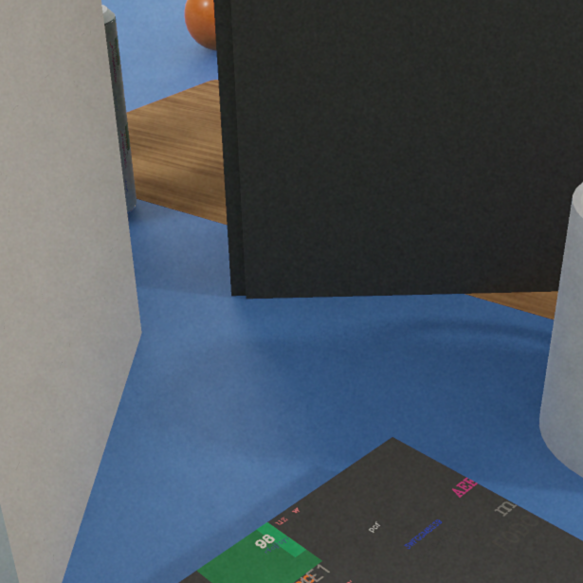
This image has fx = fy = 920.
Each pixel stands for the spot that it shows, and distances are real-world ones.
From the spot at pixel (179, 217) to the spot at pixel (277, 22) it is 0.19 metres.
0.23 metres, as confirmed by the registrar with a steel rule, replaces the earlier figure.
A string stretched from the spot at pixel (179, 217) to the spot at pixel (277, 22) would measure 0.23 metres.
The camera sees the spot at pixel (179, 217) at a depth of 0.7 metres.
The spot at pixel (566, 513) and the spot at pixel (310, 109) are 0.26 metres apart.
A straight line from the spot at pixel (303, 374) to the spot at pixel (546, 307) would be 0.16 metres long.
